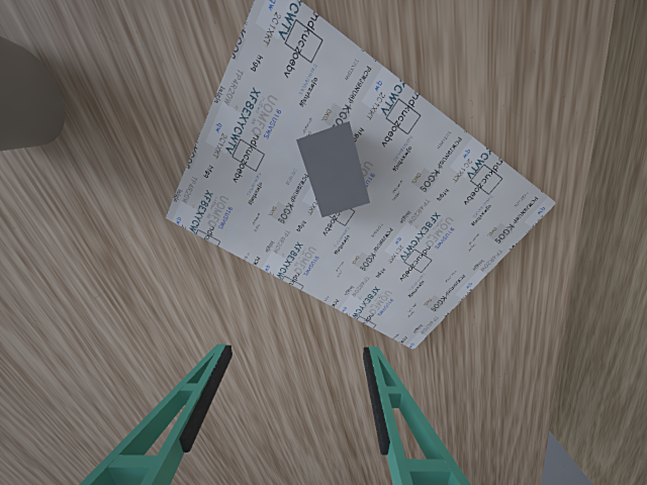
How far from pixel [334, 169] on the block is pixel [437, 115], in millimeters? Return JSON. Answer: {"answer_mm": 75}
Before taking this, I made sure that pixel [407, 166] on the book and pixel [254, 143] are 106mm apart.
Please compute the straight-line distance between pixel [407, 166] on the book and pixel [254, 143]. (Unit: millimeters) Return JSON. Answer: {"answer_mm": 106}
